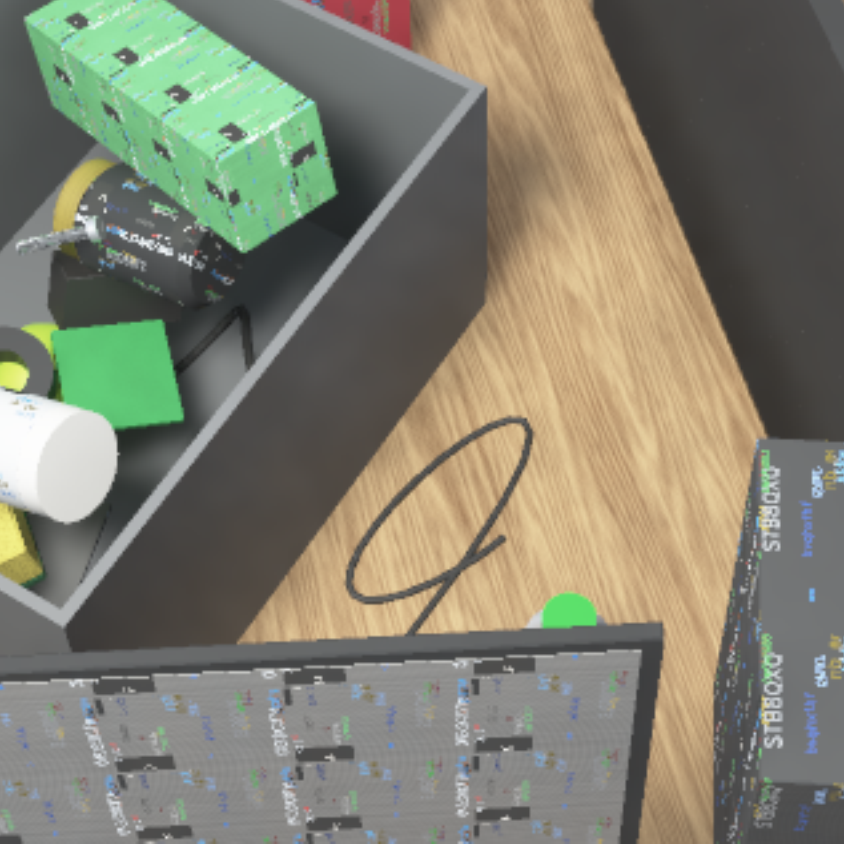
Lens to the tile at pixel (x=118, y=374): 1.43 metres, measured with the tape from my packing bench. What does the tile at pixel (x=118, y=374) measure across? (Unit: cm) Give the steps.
Distance: about 143.0 cm (your figure)
Edges: (59, 383), (170, 370)
Size in the image = sqrt((170 - 59)^2 + (383 - 370)^2) = 112 px
Focal length: about 2390 px
Physical size = distance * size in the image / focal length = 143.0 * 112 / 2390 = 6.7 cm
